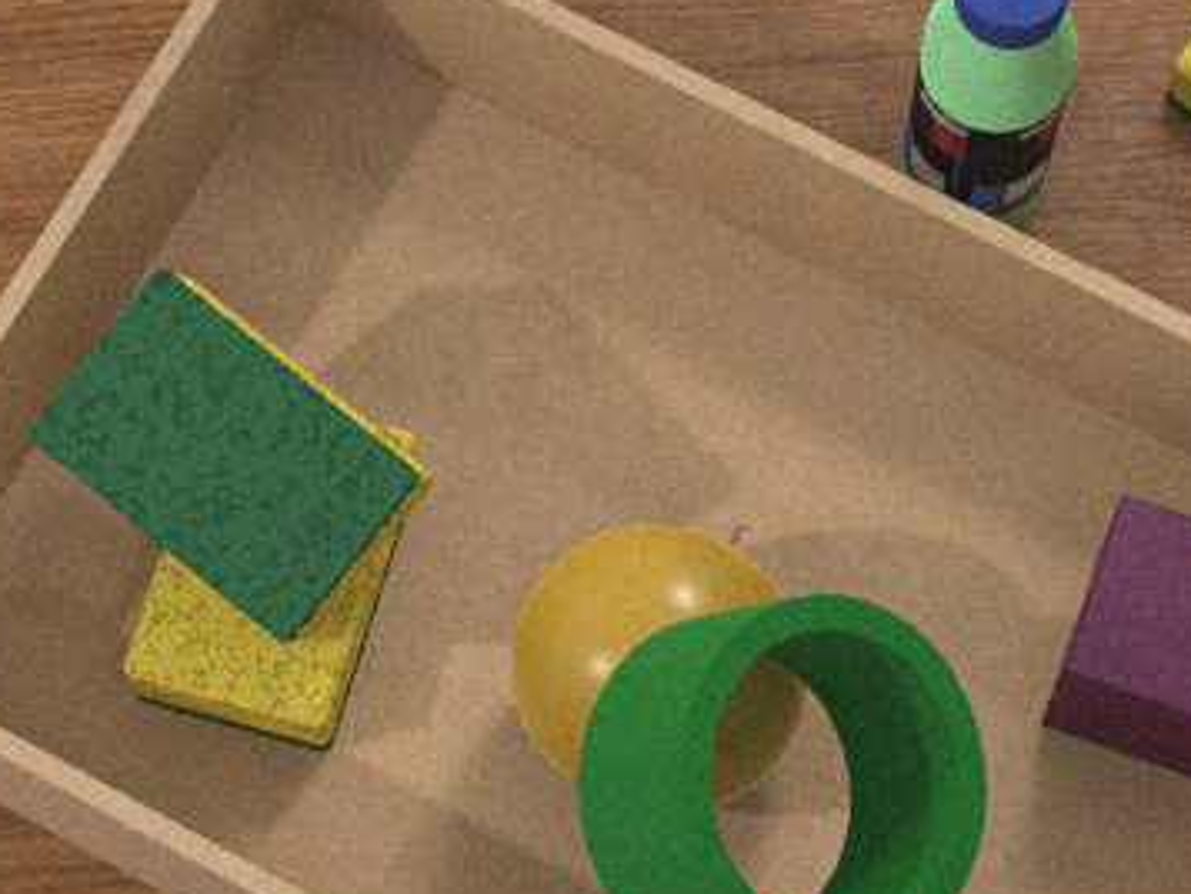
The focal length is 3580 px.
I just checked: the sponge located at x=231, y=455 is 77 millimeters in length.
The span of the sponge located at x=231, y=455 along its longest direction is 77 millimeters.
